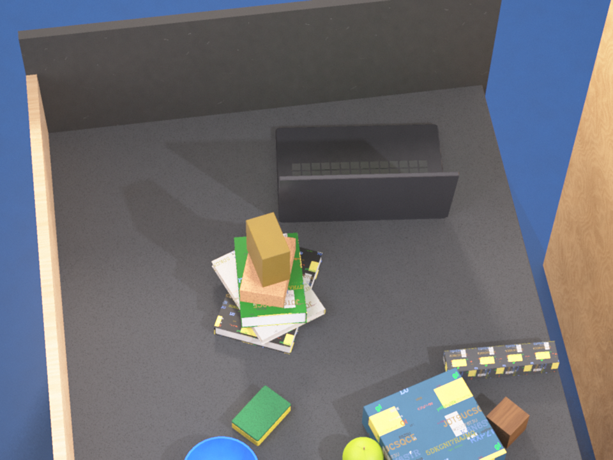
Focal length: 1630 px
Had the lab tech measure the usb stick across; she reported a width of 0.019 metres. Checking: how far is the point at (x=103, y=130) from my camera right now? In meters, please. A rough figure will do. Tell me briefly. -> The range from the camera to the point at (x=103, y=130) is 3.2 metres.
